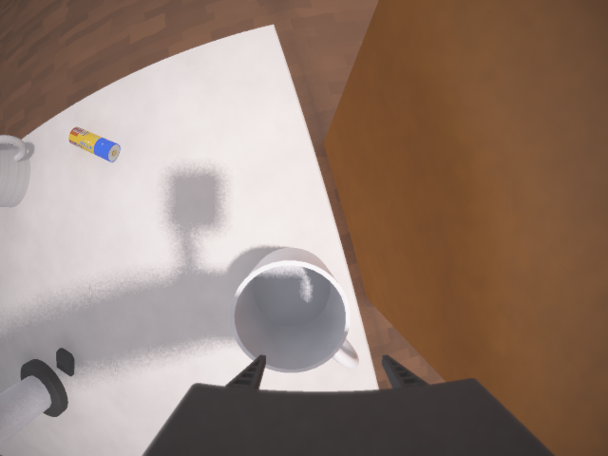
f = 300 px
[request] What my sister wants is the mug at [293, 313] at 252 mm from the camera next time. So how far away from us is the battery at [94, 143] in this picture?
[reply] I'd say 255 mm.
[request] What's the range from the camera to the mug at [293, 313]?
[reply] It's about 282 mm away.
